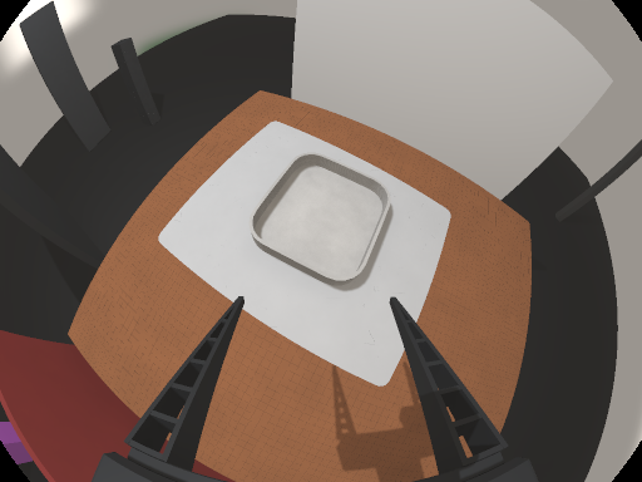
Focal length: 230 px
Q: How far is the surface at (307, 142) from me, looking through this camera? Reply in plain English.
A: It's roughly 487mm from the lens.
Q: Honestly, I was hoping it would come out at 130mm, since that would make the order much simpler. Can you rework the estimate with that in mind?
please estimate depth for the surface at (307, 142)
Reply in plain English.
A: 487mm, roughly.
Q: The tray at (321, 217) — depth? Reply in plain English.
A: 407mm.
